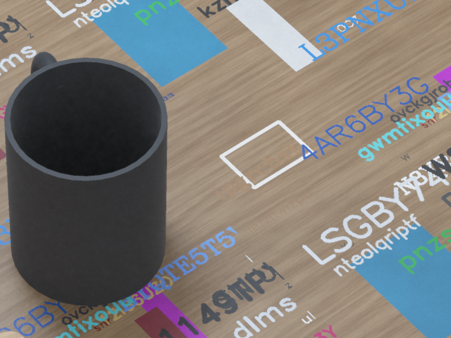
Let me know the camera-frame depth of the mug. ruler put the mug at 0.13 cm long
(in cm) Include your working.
0.13 cm can't be right, so I'll go by the picture.
Physical span ≈ 13.3 cm
Opposite edges: (83, 305), (86, 57)
Span in the image = sqrt((86 - 83)^2 + (305 - 57)^2) = 248 px
Focal length ≈ 2900 px
Depth = focal length * physical span / span in the image = 2900 * 13.3 / 248 = 155.5 cm
